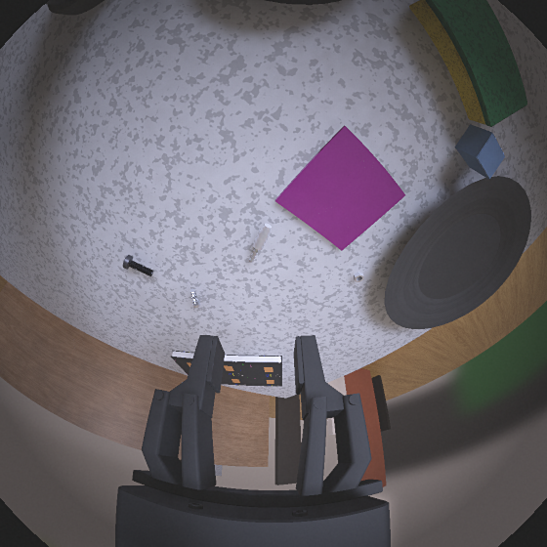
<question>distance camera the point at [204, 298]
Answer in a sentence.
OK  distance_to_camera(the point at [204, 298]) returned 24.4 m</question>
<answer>Roughly 24.4 cm. The 24.4 m figure must have the wrong number or unit.</answer>
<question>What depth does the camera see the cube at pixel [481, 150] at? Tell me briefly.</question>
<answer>Depth: 9 cm.</answer>
